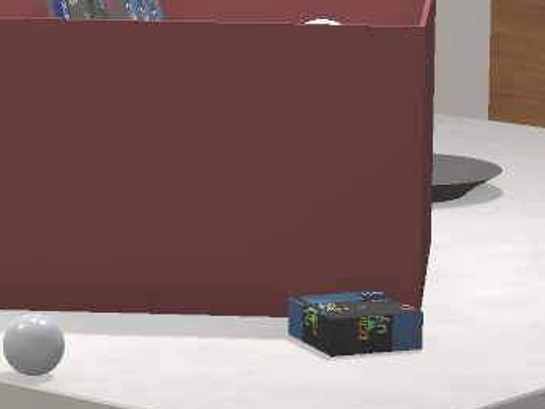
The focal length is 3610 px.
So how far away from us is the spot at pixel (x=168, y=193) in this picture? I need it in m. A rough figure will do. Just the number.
2.7
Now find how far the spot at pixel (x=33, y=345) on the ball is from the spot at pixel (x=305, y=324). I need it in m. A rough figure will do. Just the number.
0.2
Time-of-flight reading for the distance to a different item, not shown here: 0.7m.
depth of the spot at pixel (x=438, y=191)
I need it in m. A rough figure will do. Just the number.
3.1
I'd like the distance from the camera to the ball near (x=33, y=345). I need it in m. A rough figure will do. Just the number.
2.5
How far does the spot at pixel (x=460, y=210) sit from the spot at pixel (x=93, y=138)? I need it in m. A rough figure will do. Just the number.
0.5
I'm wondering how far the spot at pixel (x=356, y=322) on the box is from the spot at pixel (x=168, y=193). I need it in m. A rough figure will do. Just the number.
0.2
